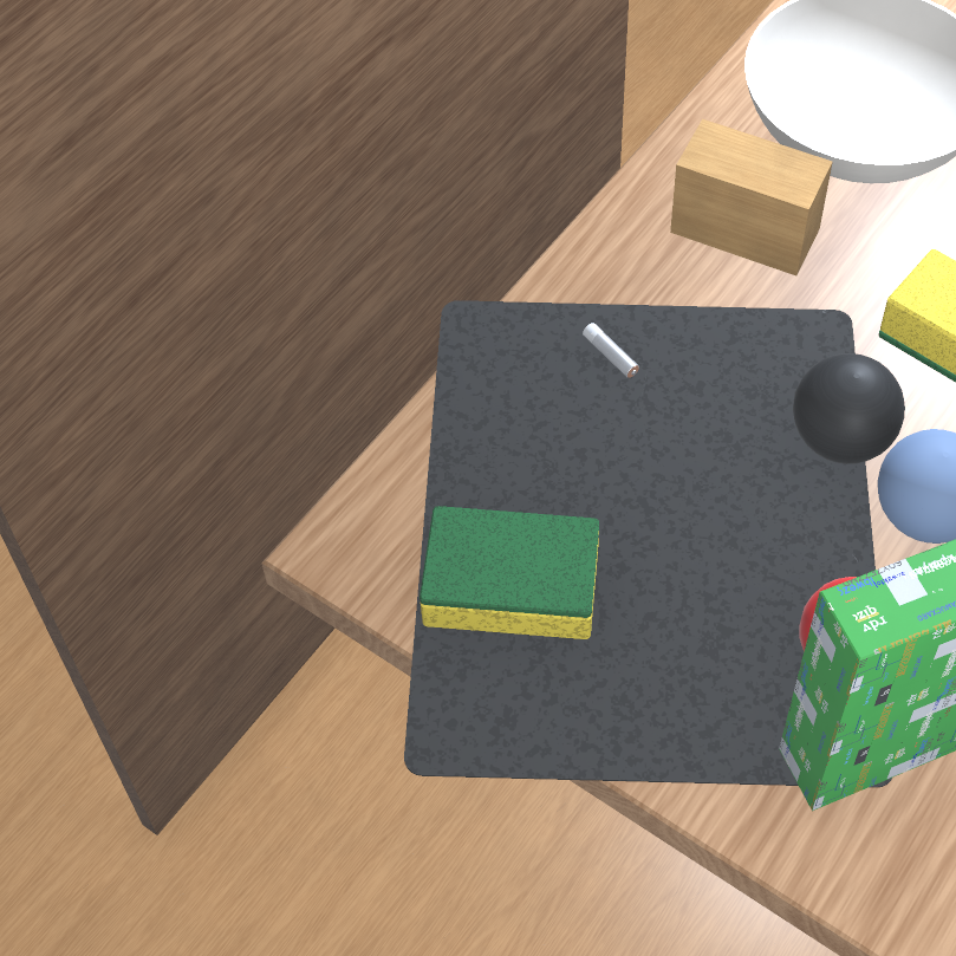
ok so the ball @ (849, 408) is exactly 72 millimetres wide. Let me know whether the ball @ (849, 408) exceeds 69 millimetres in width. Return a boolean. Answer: True
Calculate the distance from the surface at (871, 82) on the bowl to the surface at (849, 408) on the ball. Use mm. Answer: 372
